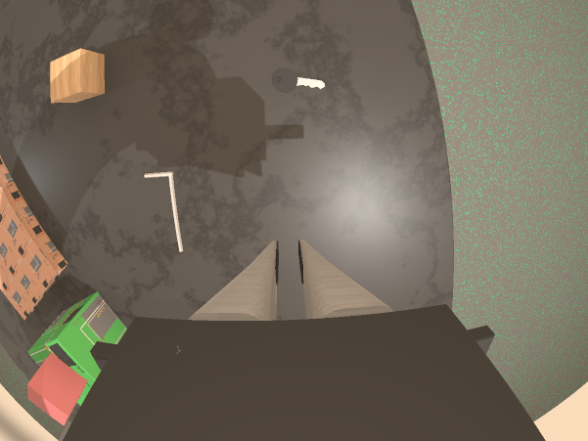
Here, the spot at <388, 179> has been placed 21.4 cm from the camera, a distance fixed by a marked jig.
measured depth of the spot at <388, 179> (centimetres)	21.4
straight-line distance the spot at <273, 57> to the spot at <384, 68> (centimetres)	8.4
